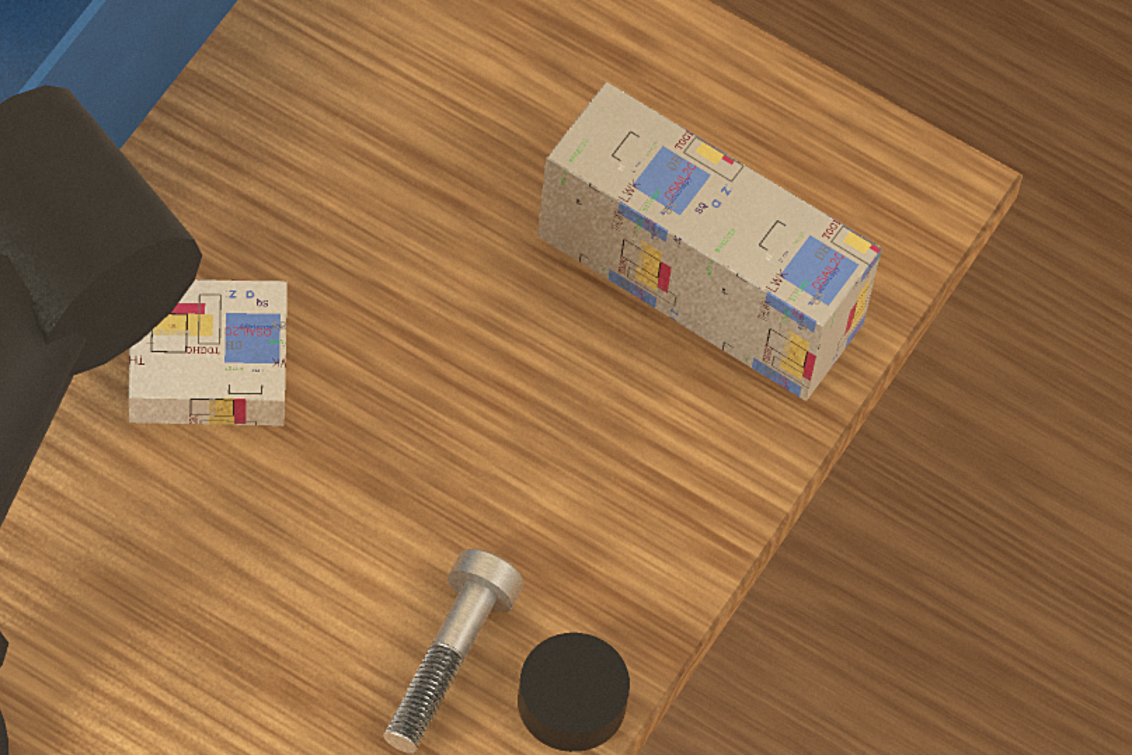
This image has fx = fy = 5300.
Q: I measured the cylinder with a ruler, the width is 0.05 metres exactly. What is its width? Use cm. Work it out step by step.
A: True span = 5.0 cm, as given
No estimate is needed, so the answer is 5.0 cm.
